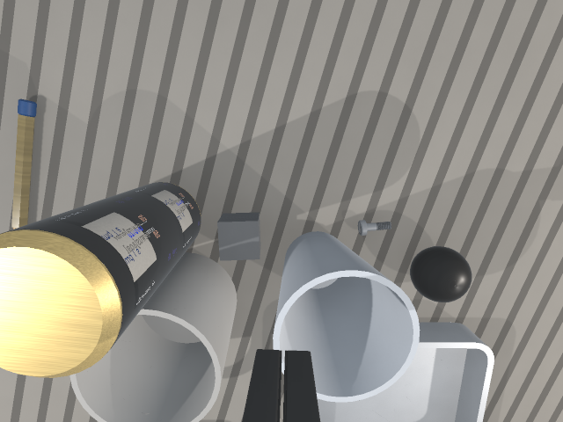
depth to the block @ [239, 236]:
0.207 m
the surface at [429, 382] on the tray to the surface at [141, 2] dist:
0.358 m
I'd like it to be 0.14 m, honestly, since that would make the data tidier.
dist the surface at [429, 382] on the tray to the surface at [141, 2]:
0.358 m
